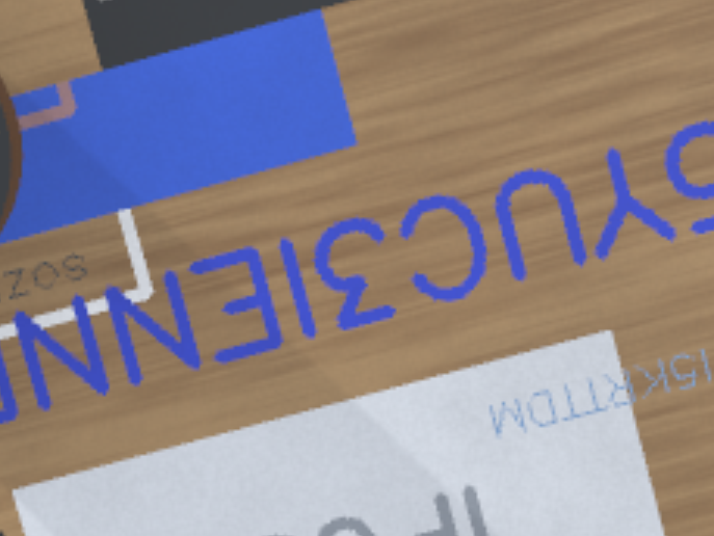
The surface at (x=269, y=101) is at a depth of 260 mm.
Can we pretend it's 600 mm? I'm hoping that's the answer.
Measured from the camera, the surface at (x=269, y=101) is 260 mm away.
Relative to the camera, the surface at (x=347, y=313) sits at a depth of 265 mm.
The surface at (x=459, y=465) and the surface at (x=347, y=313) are 28 mm apart.
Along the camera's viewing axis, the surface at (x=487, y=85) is 262 mm out.
